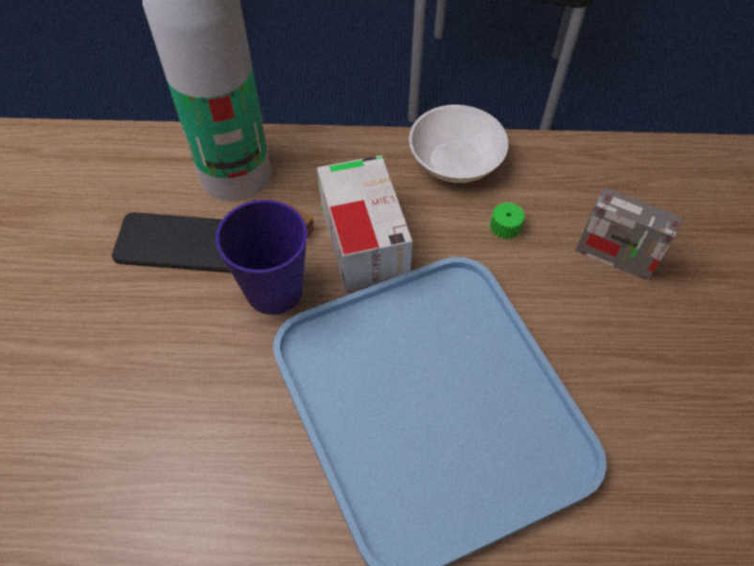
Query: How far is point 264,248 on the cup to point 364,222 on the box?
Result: approximately 115 mm
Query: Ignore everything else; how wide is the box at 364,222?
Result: approximately 80 mm
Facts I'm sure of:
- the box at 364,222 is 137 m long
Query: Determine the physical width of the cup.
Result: approximately 89 mm
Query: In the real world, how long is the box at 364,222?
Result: 137 m can't be right. It looks like about 137 mm.
